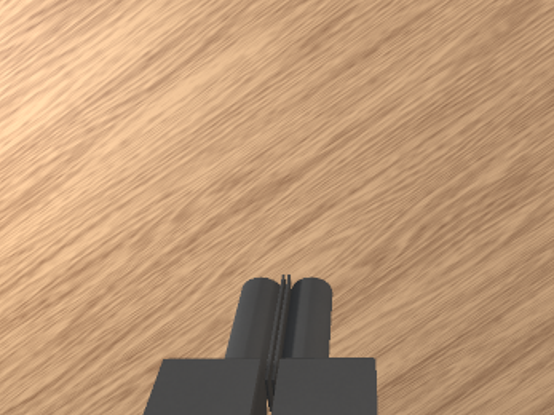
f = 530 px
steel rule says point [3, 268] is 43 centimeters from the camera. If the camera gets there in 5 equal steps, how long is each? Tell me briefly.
That comes to 8.6 centimeters.
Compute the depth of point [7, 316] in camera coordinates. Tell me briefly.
It's 44.1 centimeters away.
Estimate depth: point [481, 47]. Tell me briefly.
The depth is 34.6 centimeters.
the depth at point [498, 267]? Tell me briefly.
The depth is 39.1 centimeters.
